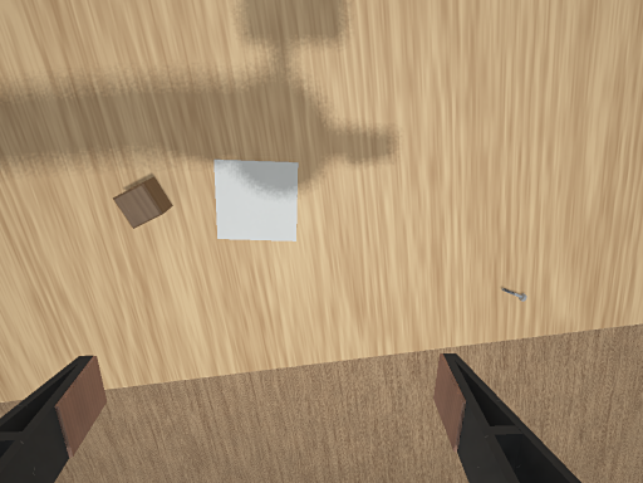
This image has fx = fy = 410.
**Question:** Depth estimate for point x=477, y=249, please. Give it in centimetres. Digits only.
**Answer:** 37.1

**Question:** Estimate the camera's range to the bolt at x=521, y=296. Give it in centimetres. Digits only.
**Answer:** 38.3

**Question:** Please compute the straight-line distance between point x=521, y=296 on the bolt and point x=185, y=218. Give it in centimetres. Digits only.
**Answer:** 31.1

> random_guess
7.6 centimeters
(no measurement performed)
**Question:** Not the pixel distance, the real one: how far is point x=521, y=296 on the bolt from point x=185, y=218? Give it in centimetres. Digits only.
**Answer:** 31.1

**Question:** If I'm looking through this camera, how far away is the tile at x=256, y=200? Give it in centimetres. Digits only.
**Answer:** 34.8

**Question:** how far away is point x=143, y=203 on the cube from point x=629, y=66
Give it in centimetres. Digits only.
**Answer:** 39.2

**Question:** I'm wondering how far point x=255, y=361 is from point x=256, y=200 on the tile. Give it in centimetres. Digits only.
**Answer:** 16.3

